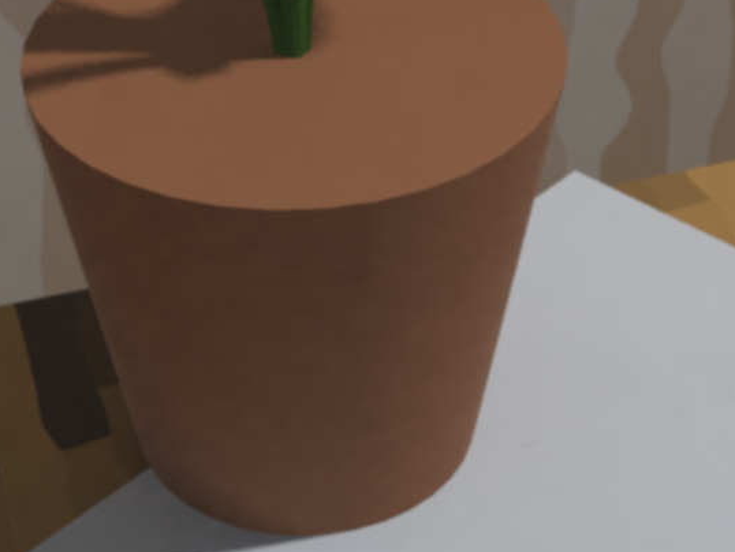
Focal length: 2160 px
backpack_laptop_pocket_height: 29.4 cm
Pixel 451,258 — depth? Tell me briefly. Measured from the camera, pixel 451,258 is 42.6 cm away.
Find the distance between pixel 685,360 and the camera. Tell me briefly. The distance from the camera to pixel 685,360 is 52.3 cm.
